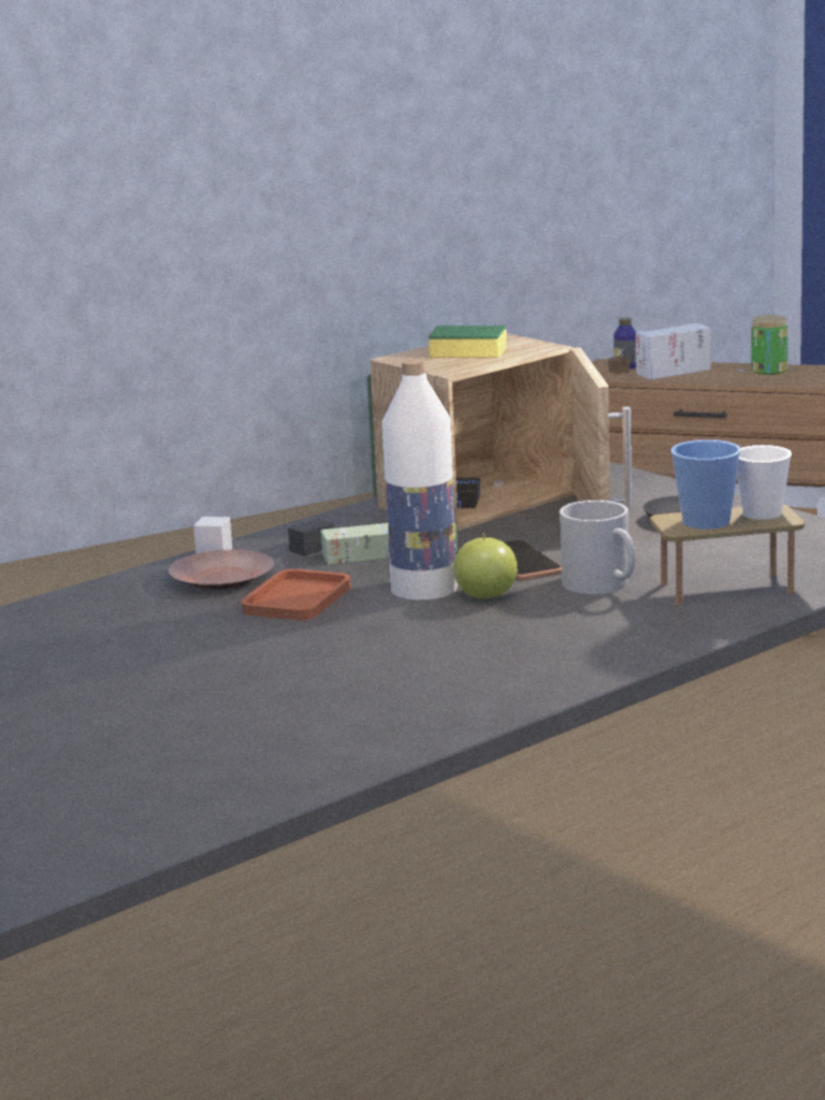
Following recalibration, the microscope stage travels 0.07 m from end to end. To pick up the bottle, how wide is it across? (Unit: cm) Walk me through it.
Depth ≈ 280.5 cm
Edges: (386, 480), (451, 477)
Size in the image = √((451 − 386)² + (480 − 477)²) = 65 px
Focal length ≈ 2160 px
Actual size = depth × size in the image ÷ focal length = 280.5 × 65 ÷ 2160 = 8.4 cm
